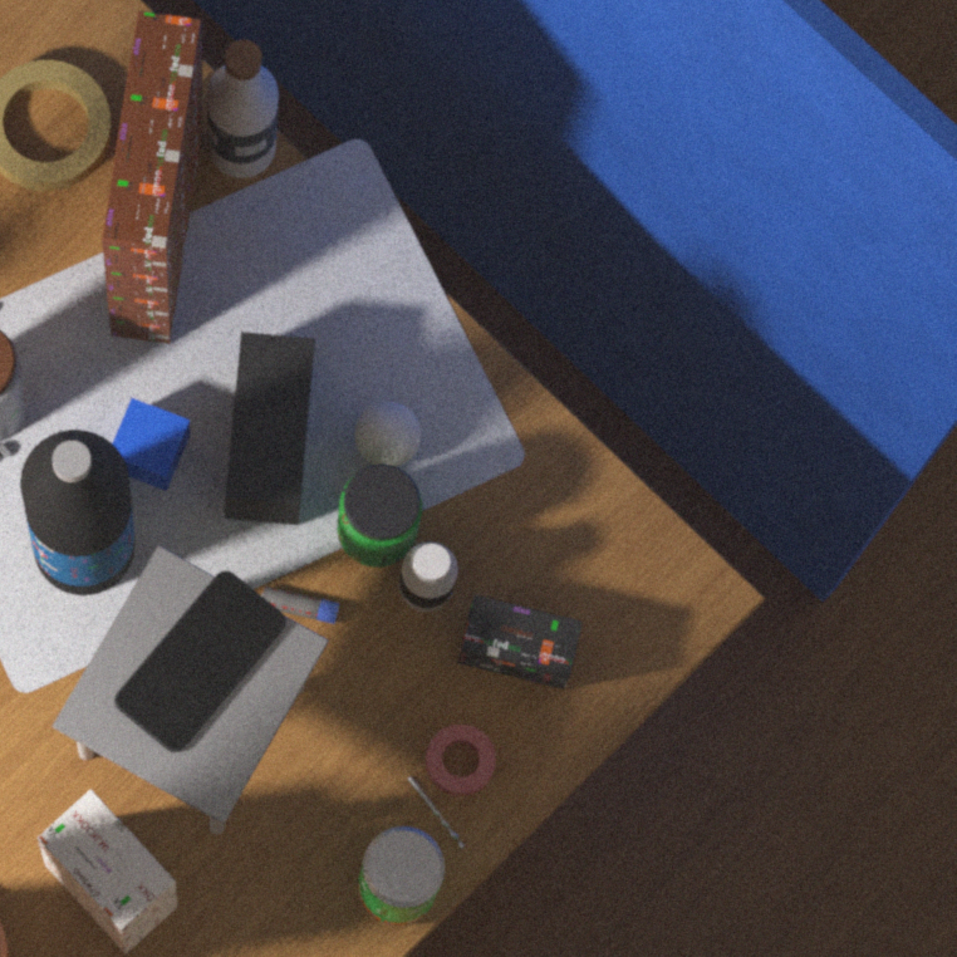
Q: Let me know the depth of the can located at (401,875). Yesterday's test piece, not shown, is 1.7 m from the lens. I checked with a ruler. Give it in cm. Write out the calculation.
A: Real size ~ 6.4 cm
Edge pixels: (363, 863), (438, 888)
Size in the image = sqrt((438 - 363)**2 + (888 - 863)**2) = 79 px
Focal length ~ 3940 px
Depth = focal length * real size / size in the image = 3940 * 6.4 / 79 = 319.2 cm
